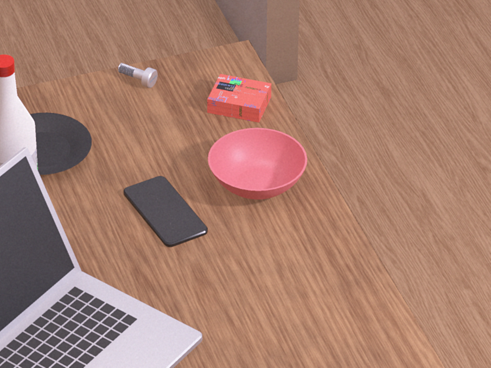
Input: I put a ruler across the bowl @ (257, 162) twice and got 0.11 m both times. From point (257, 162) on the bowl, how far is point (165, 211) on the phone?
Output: 0.14 m
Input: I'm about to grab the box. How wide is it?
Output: 0.07 m
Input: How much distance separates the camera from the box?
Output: 2.77 m
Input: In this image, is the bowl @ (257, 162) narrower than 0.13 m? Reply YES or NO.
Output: YES
